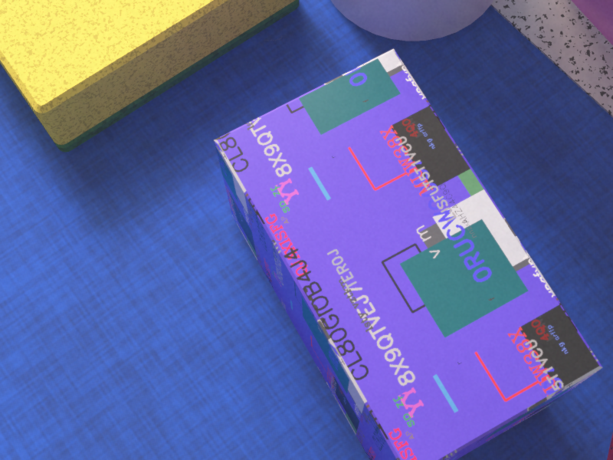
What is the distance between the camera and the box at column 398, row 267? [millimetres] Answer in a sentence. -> Seen from the camera, the box at column 398, row 267 lies at a depth of 294 mm.
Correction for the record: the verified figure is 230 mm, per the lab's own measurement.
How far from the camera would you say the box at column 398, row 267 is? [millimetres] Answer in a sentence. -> Measured from the camera, the box at column 398, row 267 is 230 mm away.
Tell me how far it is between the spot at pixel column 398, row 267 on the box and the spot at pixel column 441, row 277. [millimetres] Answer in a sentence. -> Taking depth into account, the spot at pixel column 398, row 267 on the box and the spot at pixel column 441, row 277 are 10 mm apart.
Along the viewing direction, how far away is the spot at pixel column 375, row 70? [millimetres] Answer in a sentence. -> The camera is separated from the spot at pixel column 375, row 70 by 246 mm.
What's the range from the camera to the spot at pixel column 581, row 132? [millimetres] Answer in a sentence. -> The range from the camera to the spot at pixel column 581, row 132 is 302 mm.
